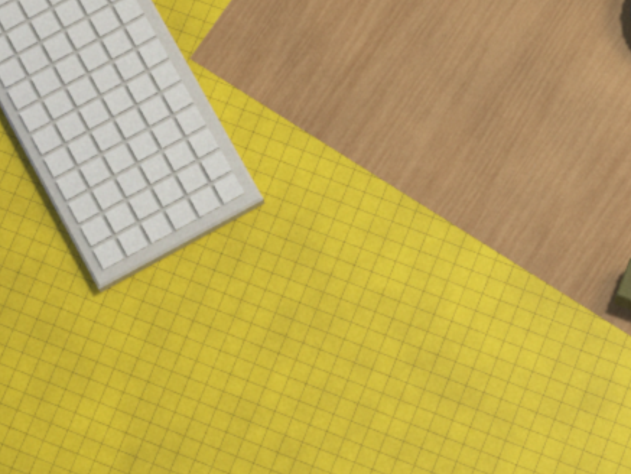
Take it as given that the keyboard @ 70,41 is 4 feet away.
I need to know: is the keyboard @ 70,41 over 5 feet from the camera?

No.

